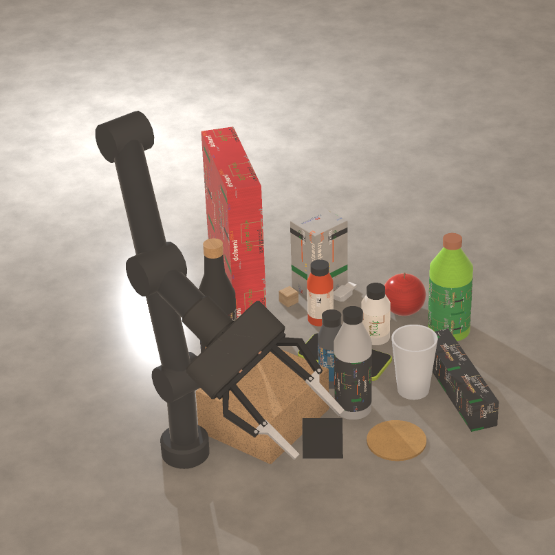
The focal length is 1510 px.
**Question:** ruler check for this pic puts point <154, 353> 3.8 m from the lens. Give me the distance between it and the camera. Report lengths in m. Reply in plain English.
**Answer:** Along the camera's viewing axis, point <154, 353> is 3.8 m out.

